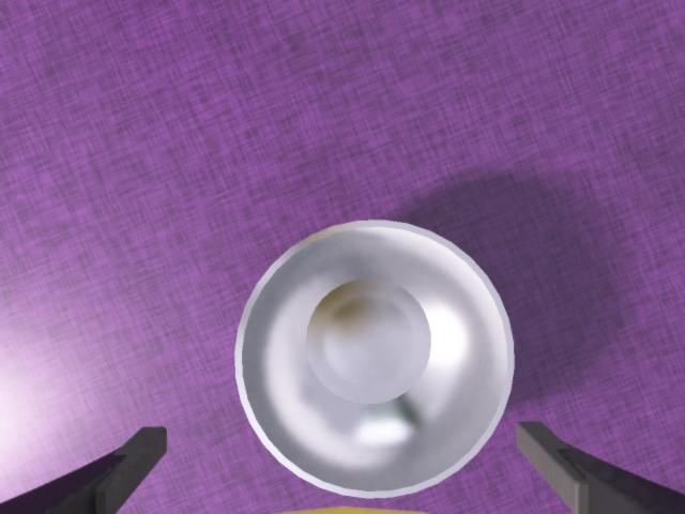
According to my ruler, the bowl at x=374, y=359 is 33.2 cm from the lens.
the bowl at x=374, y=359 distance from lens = 33.2 cm
